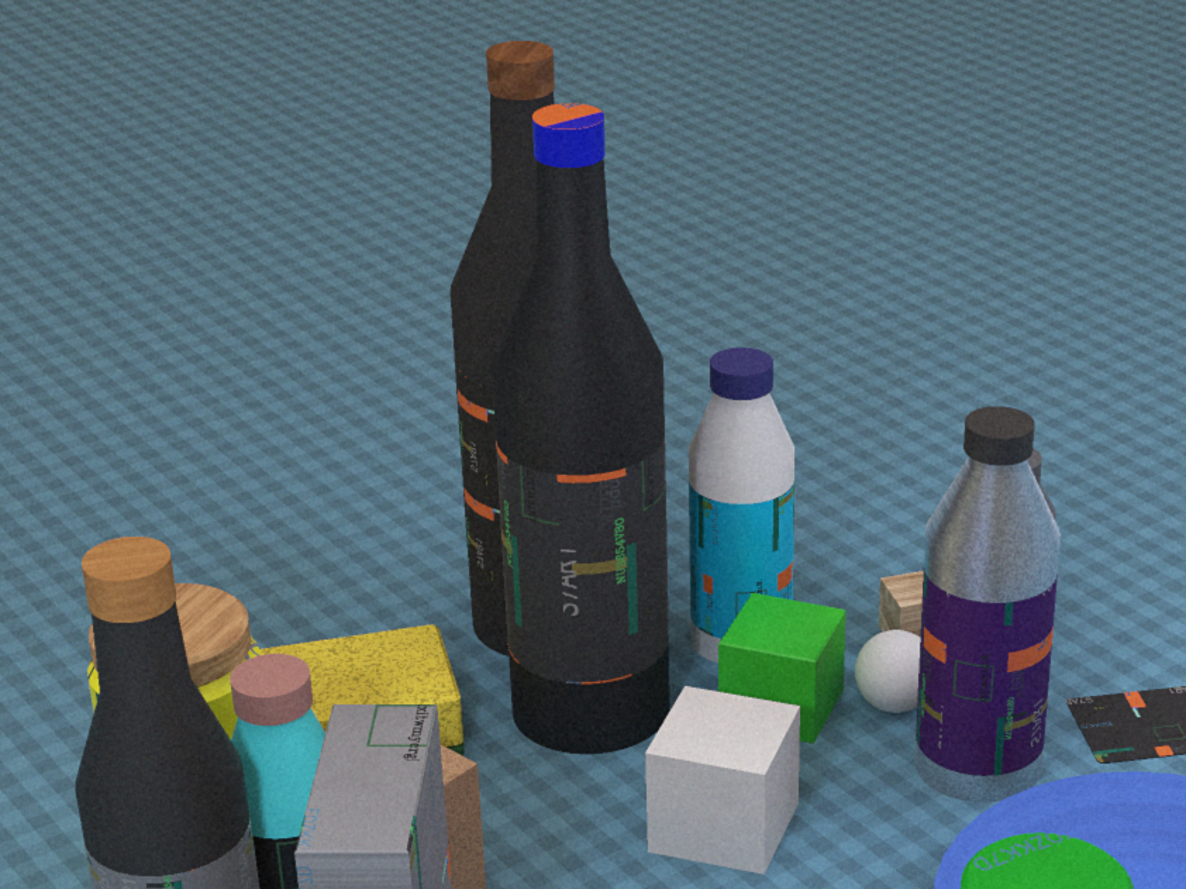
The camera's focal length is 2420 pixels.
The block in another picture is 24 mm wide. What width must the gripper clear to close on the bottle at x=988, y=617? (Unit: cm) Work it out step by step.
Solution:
Distance ≈ 106.8 cm
Opposite edges: (922, 599), (1054, 608)
Apparent span = sqrt((1054 - 922)^2 + (608 - 599)^2) = 132 px
Physical span = distance * apparent span / focal length = 106.8 * 132 / 2420 = 5.8 cm
